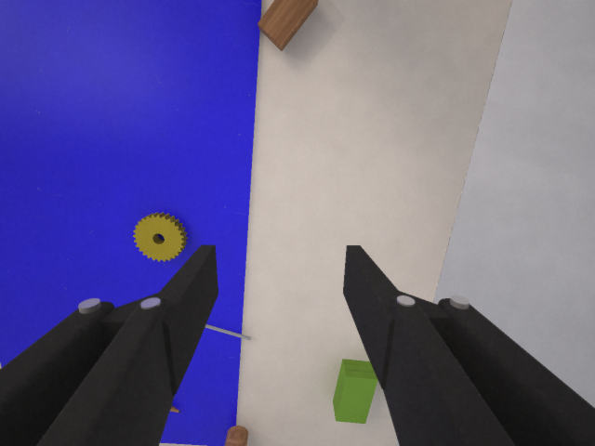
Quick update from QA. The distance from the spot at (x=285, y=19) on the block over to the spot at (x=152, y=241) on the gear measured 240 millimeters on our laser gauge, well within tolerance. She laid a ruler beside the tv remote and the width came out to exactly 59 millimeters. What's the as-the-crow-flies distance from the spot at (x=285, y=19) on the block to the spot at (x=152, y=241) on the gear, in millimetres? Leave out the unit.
240
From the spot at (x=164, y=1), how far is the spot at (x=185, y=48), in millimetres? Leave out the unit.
38
